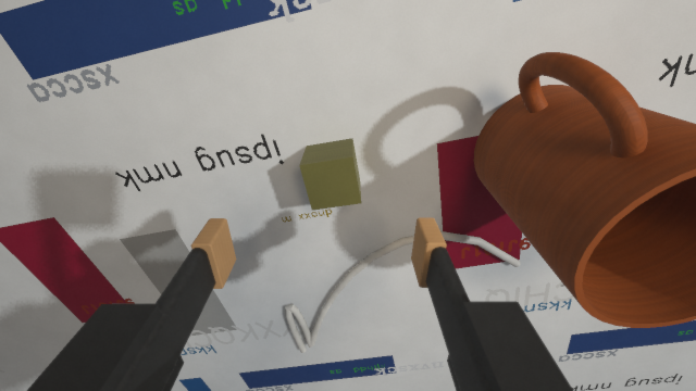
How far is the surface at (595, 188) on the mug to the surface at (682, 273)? 81 millimetres
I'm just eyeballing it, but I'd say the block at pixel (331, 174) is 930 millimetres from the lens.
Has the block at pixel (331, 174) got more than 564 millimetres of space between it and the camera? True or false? false
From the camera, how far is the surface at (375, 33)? 178 millimetres
